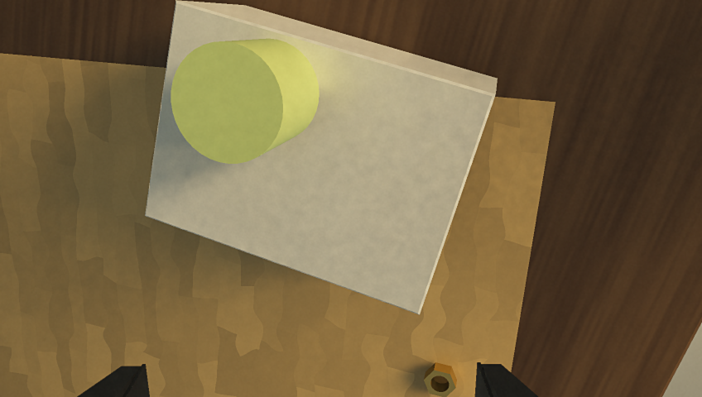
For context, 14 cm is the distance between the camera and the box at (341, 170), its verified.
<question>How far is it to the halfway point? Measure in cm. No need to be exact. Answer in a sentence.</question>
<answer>That comes to 7 cm.</answer>
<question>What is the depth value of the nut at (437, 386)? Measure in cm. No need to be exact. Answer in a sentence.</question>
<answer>The camera is 19 cm from the nut at (437, 386).</answer>
